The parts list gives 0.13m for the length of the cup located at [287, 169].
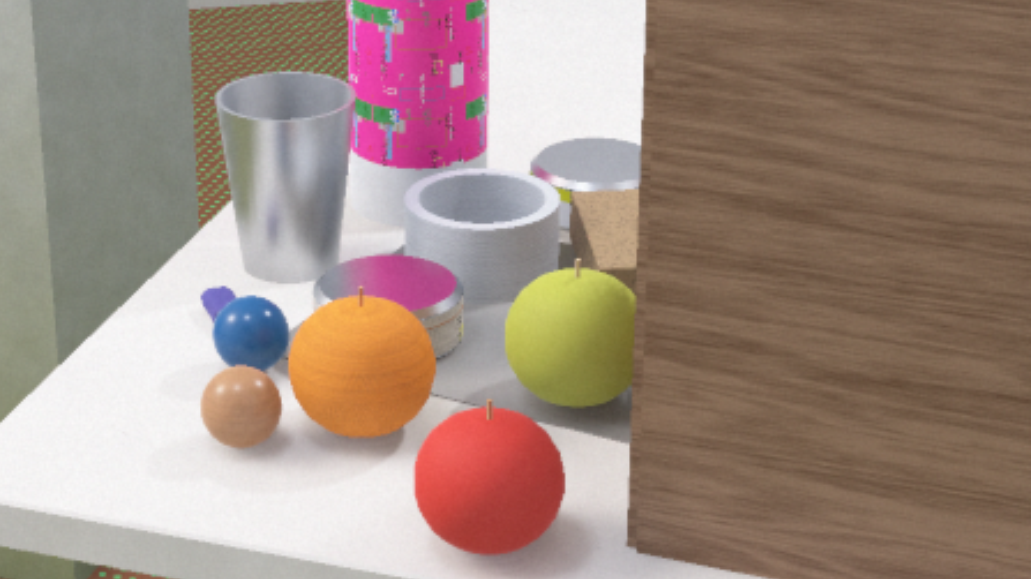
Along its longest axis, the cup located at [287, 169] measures 0.13m.
